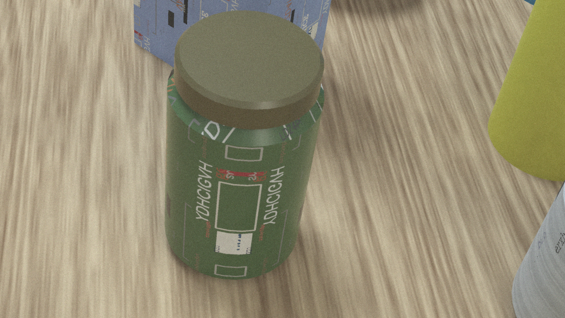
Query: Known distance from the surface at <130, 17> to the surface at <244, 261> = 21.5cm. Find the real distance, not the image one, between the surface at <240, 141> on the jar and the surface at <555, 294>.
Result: It comes to 15.7cm.
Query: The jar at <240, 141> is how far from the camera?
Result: Depth: 34.5cm.
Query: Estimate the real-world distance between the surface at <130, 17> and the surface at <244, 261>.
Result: It comes to 21.5cm.
